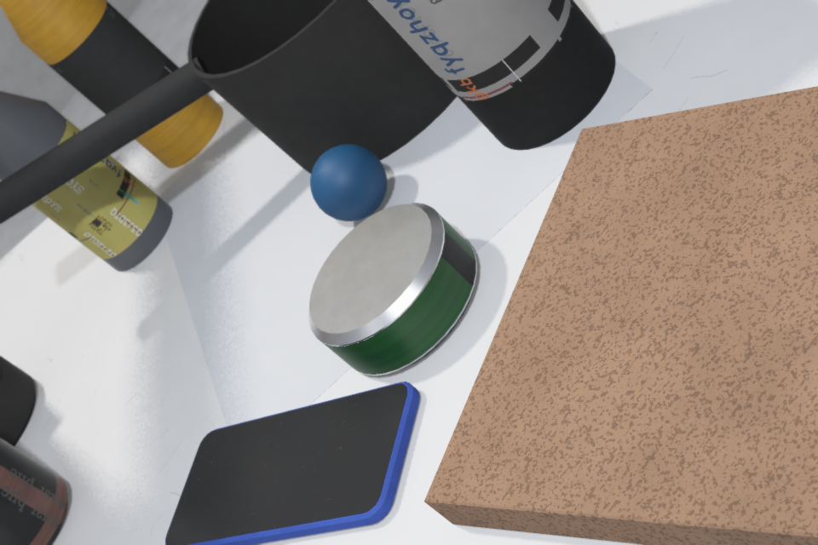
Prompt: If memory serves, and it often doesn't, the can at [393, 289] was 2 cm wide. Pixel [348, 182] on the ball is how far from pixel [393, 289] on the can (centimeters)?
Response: 11.4 cm.

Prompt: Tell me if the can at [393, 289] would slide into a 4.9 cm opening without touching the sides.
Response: No.

